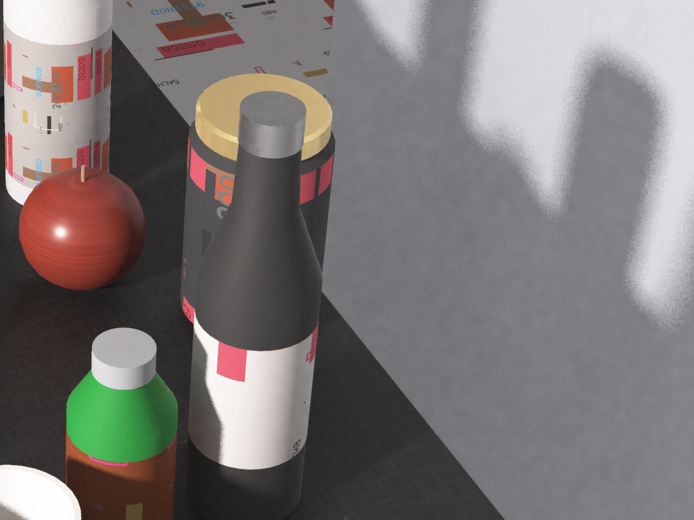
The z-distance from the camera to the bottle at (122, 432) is 93.8 centimeters.
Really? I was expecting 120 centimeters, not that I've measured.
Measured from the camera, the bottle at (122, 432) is 93.8 centimeters away.
